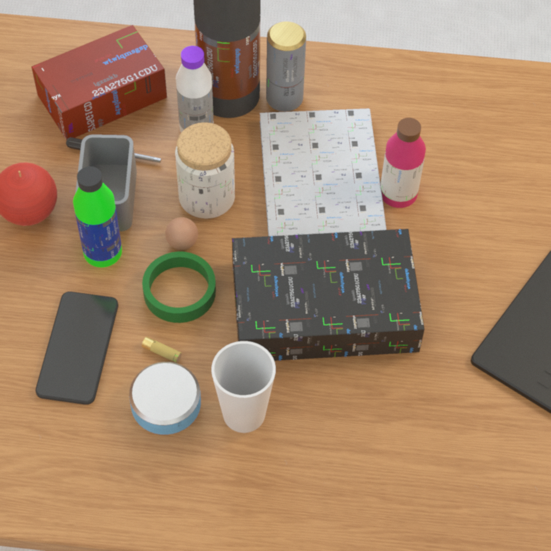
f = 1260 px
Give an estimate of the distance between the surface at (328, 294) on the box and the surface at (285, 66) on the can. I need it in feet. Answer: ~1.1 feet
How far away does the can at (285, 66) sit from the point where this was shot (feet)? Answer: ~5.6 feet
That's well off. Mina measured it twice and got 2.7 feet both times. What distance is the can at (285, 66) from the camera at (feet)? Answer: 2.7 feet
